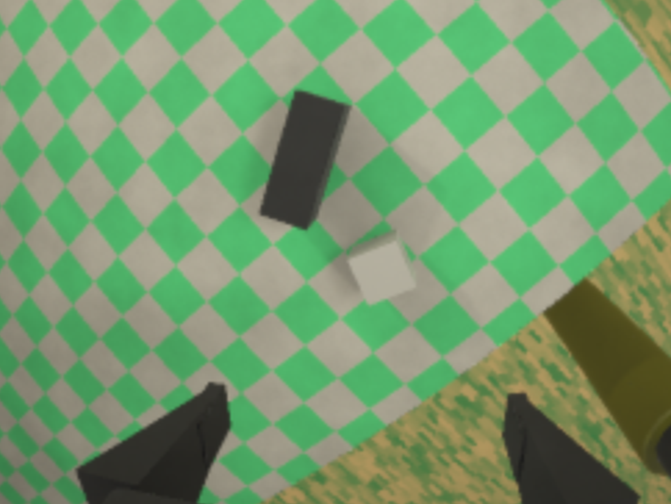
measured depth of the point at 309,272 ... 39.4 cm
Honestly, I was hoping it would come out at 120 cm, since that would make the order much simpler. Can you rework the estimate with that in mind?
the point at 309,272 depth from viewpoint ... 39.4 cm
